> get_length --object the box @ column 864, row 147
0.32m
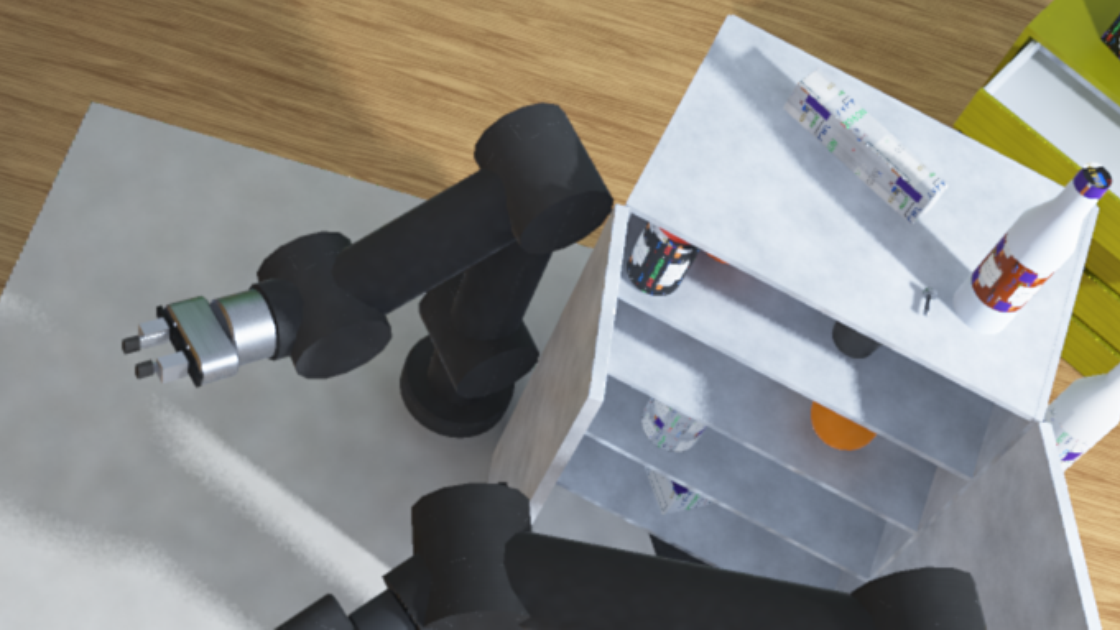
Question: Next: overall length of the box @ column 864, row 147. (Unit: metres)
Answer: 0.32 m

